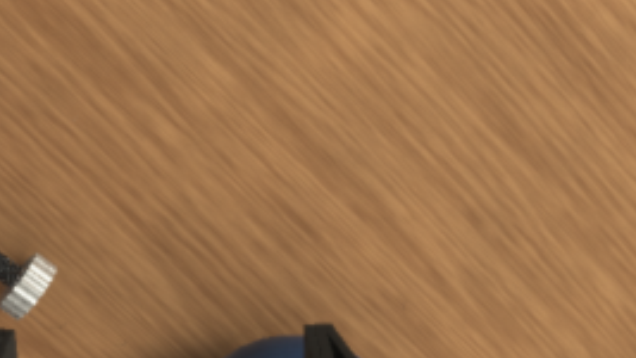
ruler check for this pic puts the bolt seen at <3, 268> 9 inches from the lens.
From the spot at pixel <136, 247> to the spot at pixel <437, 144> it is 4 inches.
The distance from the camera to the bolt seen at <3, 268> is 9 inches.
